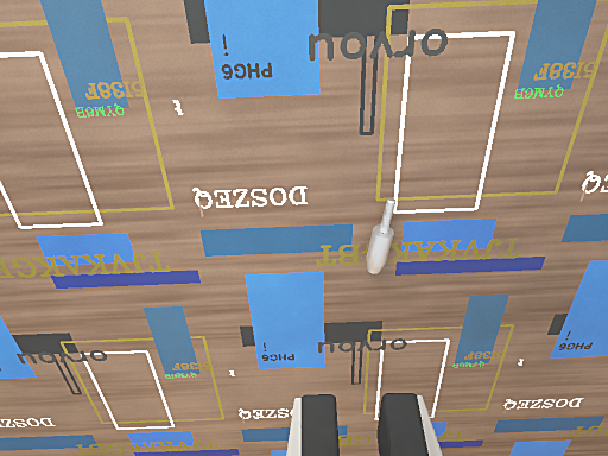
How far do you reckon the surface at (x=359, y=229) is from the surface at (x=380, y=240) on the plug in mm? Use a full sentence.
The direct distance between the surface at (x=380, y=240) on the plug and the surface at (x=359, y=229) works out to 13 mm.

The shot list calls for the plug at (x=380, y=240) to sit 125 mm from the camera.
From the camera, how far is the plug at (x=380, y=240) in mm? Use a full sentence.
Seen from the camera, the plug at (x=380, y=240) lies at a depth of 236 mm.

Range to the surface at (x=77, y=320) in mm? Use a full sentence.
In camera coordinates, the surface at (x=77, y=320) has a depth of 279 mm.

